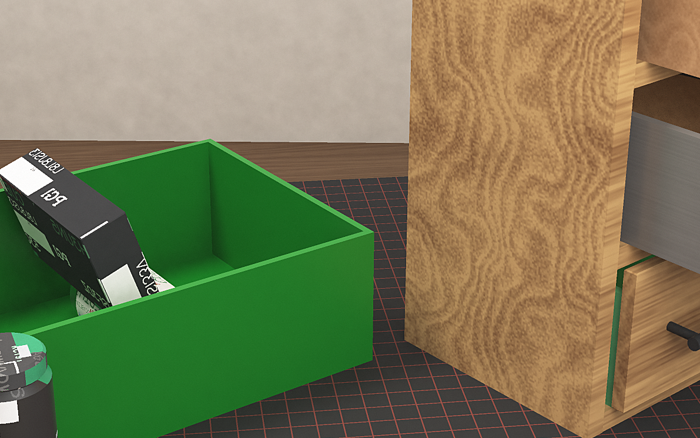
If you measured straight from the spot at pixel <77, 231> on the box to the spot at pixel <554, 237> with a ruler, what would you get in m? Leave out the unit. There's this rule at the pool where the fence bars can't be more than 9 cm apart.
0.364

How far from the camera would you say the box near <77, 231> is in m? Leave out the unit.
1.105

